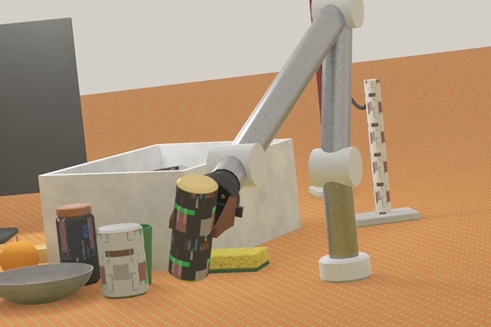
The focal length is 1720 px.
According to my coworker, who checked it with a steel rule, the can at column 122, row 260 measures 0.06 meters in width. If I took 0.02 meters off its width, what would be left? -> 0.04 meters
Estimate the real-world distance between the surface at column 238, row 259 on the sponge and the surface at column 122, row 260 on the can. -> 0.19 meters
